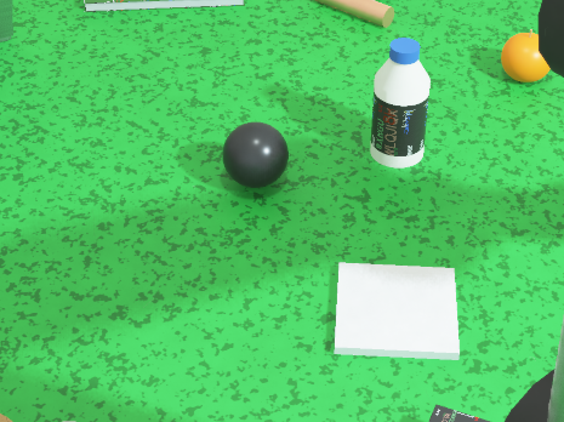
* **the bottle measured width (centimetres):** 5.4
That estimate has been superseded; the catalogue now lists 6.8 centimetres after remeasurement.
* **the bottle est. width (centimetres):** 6.8
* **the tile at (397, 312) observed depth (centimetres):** 129.2
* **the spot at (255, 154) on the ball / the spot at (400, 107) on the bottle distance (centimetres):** 19.5
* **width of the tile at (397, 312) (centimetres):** 13.2
